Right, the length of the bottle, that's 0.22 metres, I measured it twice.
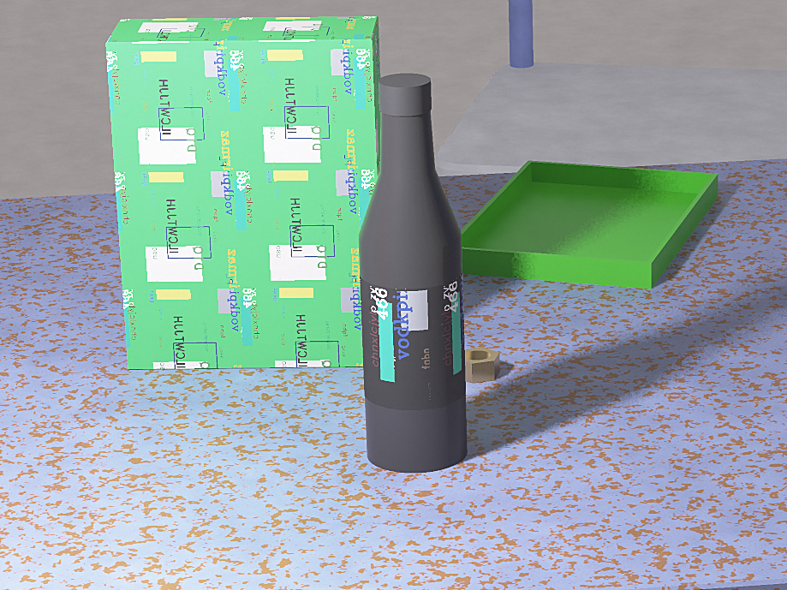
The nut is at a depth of 1.71 metres.
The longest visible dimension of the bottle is 0.22 metres.
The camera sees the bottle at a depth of 1.55 metres.
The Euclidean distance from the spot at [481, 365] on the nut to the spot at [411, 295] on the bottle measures 0.17 metres.
